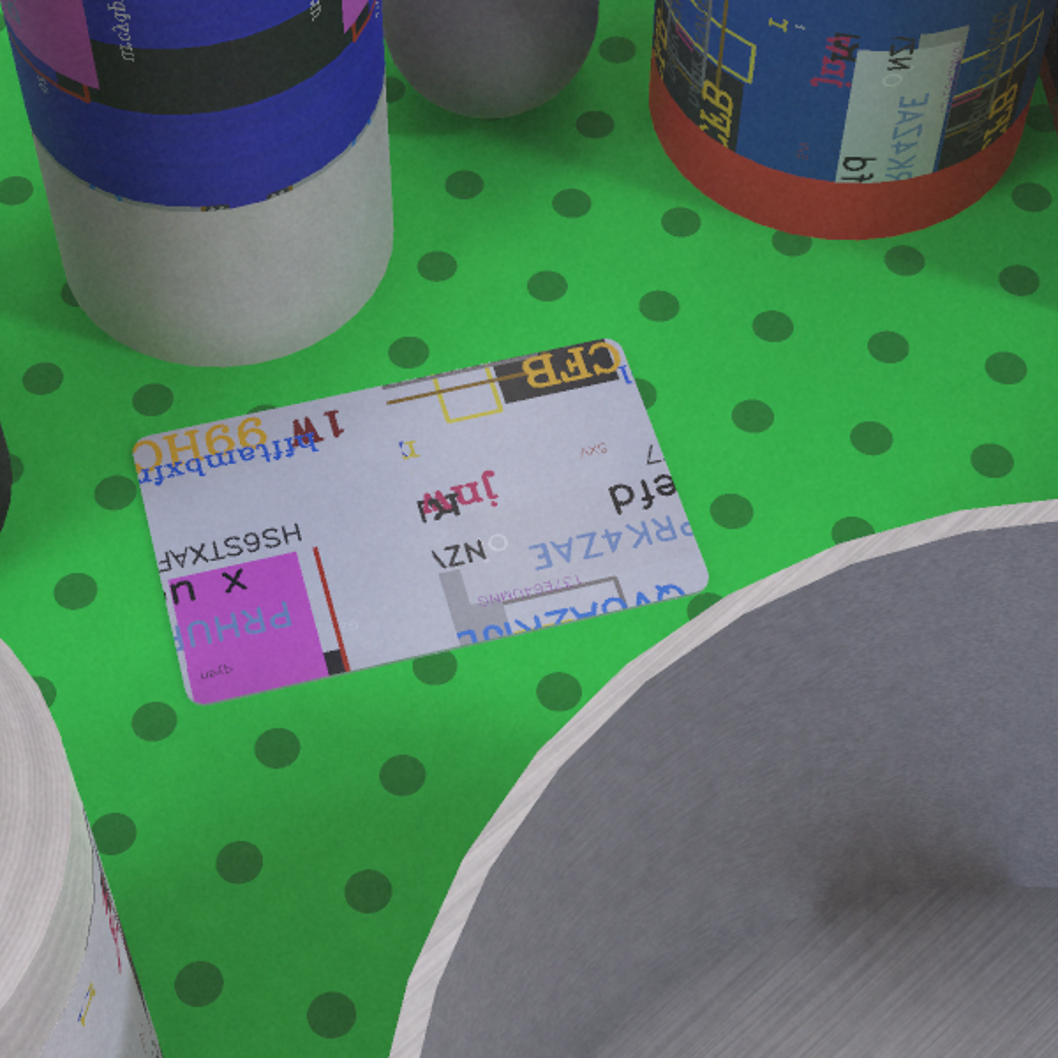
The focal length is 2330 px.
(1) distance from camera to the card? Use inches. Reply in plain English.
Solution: The card sits 15.1 in from the camera.
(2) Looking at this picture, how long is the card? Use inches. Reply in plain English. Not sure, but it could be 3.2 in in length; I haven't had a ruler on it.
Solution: The longest visible dimension of the card is 3.4 in.
